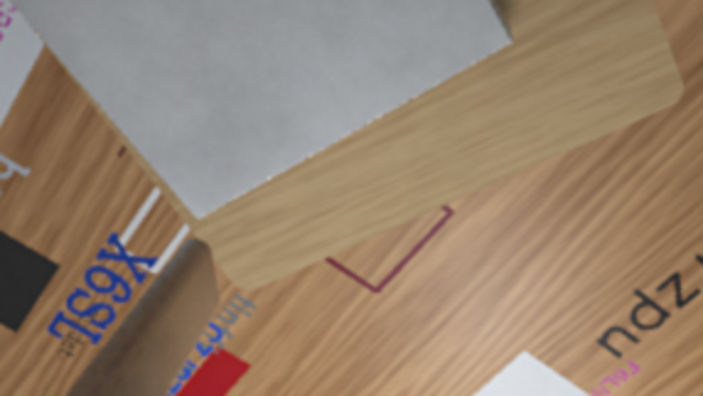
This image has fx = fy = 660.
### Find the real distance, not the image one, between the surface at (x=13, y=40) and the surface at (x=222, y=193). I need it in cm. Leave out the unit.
12.3

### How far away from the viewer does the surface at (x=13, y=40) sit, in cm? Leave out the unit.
34.6

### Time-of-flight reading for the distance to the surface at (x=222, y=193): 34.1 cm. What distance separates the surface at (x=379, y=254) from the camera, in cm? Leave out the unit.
38

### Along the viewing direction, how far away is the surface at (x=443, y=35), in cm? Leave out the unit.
28.5

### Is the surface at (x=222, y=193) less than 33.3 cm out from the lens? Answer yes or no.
No

